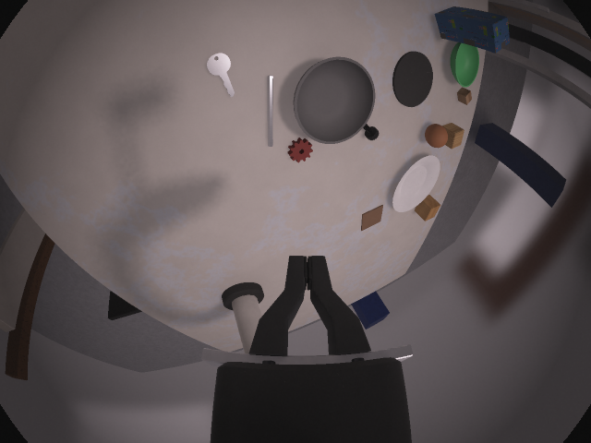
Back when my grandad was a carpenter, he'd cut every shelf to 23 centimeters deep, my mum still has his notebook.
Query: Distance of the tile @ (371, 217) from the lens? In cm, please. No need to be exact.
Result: 42 centimeters.
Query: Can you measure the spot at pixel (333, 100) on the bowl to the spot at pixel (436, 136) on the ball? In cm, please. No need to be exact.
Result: 20 centimeters.
